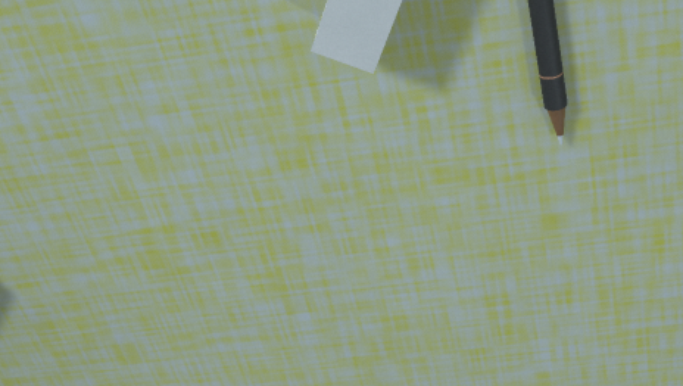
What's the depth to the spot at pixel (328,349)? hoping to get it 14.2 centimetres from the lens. It's roughly 45.6 centimetres from the lens.
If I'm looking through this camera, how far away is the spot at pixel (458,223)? That's 40.7 centimetres.
